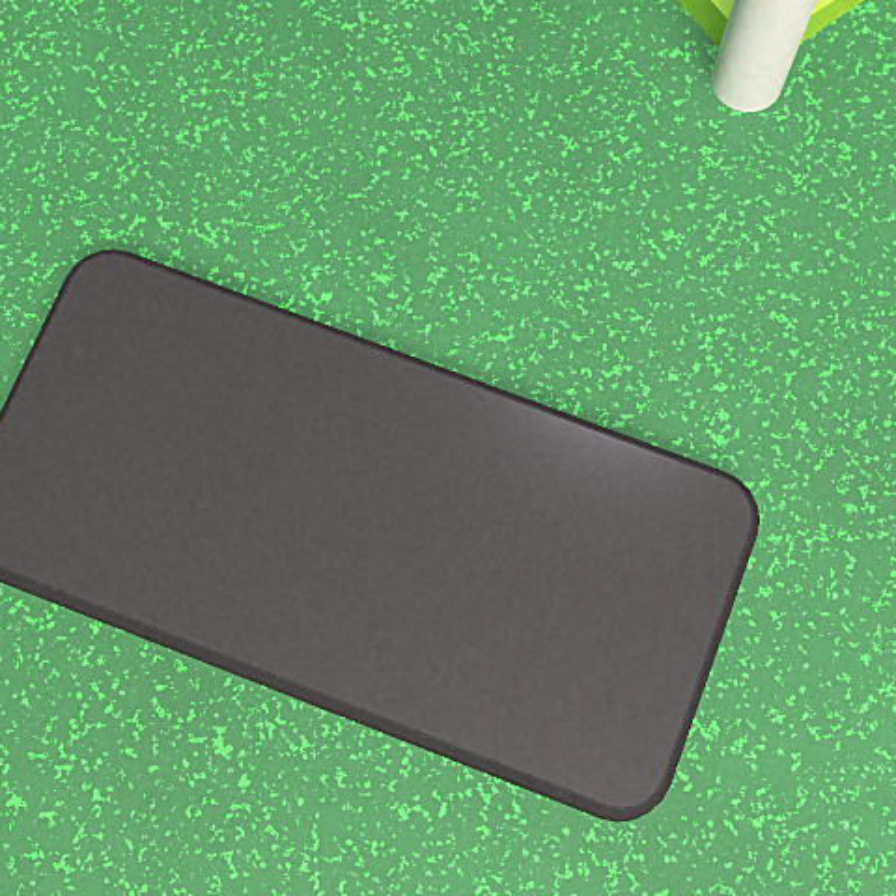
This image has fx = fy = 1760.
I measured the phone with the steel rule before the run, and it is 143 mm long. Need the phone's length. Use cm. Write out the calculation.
Real span = 14.3 cm (given)
Answer: 14.3 cm
